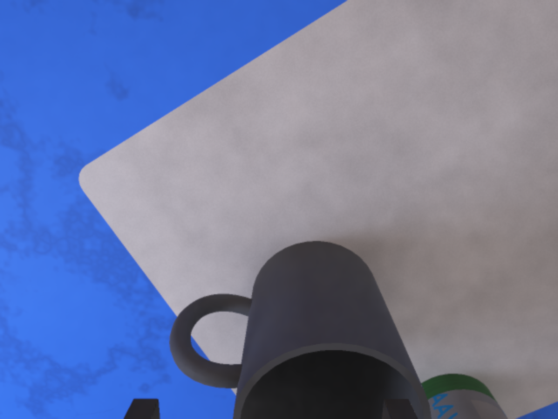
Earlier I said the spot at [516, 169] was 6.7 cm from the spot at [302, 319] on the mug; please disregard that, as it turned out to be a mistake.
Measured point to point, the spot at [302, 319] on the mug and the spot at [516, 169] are 15.7 cm apart.
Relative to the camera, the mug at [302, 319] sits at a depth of 17.2 cm.
